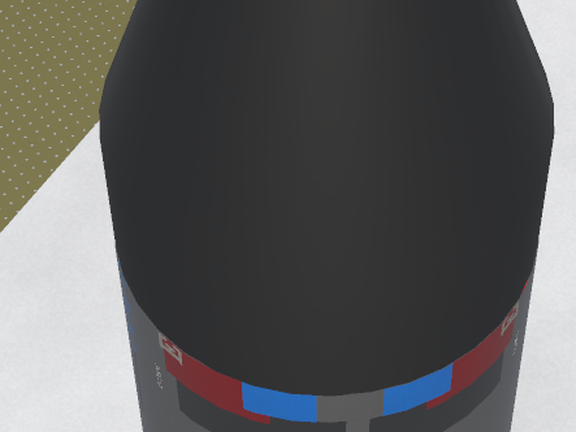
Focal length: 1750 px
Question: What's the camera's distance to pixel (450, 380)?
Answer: 9.3 inches

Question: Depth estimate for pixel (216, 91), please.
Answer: 8 inches

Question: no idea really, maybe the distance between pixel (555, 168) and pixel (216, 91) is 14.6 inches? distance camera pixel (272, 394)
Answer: 9.1 inches

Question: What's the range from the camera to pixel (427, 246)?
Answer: 8.3 inches

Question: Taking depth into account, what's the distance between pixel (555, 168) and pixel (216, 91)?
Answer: 8.3 inches

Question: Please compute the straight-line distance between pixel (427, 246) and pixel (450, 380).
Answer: 1.2 inches

